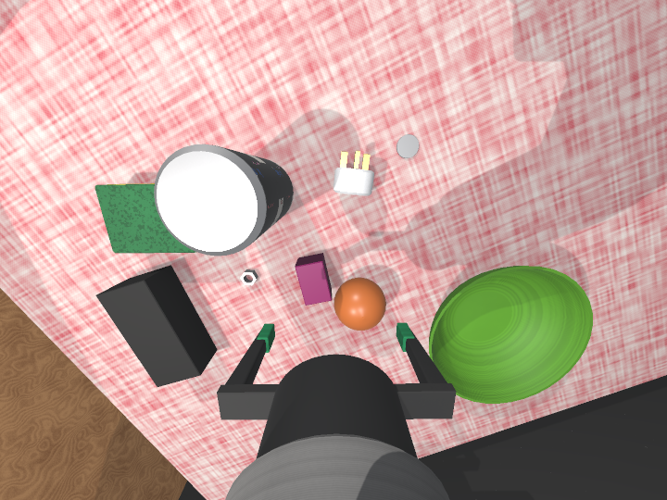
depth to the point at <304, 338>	312 millimetres
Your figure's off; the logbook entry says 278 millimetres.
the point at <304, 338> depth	278 millimetres
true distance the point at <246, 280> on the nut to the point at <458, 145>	241 millimetres
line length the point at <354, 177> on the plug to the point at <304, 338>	187 millimetres
